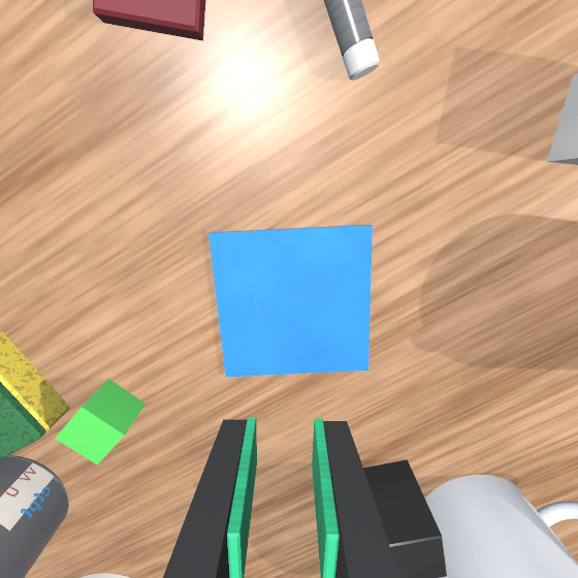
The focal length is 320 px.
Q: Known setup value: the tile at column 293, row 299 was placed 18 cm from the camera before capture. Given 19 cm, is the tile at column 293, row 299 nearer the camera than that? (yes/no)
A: yes
